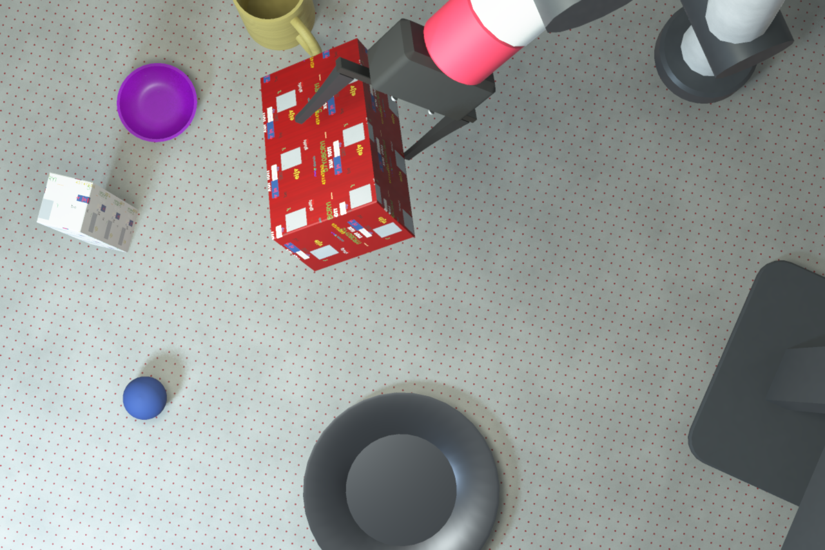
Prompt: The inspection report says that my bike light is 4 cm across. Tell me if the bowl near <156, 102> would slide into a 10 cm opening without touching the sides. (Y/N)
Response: Y.

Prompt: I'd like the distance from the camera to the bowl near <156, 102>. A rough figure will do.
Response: 126 cm.

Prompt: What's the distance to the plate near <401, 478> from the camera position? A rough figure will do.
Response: 123 cm.

